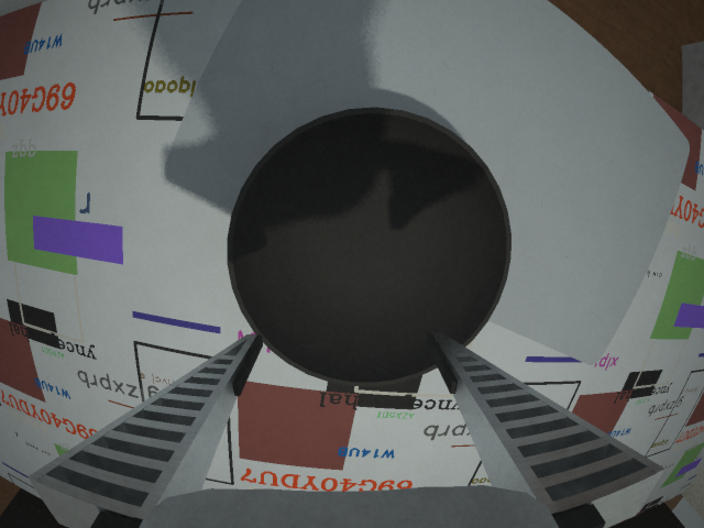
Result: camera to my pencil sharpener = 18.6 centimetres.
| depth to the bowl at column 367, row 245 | 22 centimetres |
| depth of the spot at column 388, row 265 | 22.4 centimetres |
